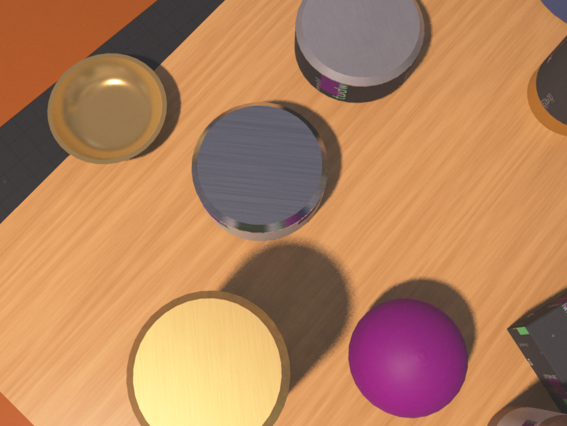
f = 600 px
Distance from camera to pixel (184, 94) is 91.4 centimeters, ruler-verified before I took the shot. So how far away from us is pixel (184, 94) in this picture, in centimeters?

91.4 centimeters

